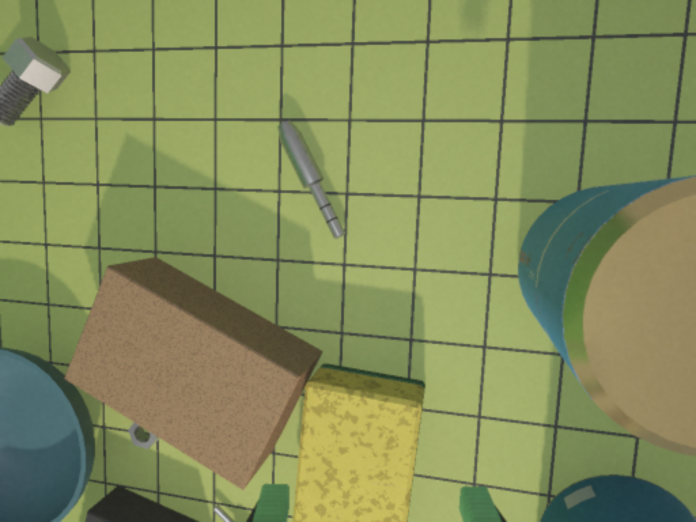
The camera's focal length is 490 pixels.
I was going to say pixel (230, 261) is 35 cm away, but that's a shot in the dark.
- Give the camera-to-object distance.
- It's 26.7 cm away.
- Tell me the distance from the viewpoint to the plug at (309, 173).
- Estimated at 24.1 cm.
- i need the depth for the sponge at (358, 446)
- 23.1 cm, roughly.
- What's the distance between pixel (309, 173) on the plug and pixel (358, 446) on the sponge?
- Straight line: 13.2 cm.
